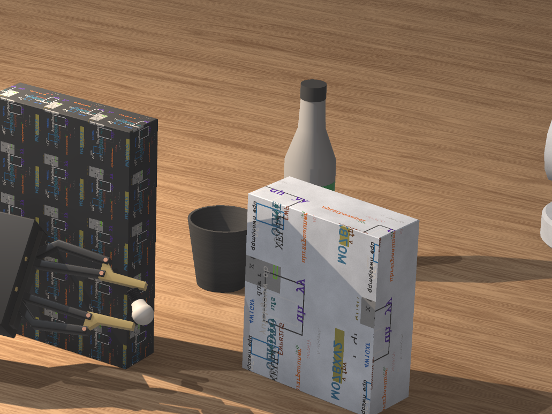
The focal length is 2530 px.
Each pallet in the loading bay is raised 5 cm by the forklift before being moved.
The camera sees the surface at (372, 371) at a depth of 261 cm.
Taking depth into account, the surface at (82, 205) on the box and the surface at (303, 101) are 34 cm apart.
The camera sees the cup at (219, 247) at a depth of 288 cm.
